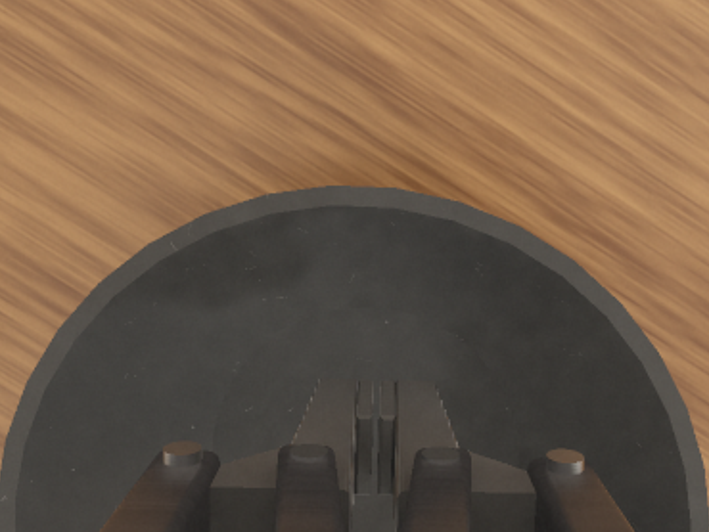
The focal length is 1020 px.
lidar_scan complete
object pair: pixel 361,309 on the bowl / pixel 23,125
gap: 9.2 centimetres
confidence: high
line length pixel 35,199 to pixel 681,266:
15.7 centimetres.
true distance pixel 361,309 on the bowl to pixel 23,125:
9.2 centimetres.
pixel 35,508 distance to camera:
21.4 centimetres.
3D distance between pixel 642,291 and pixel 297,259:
8.5 centimetres.
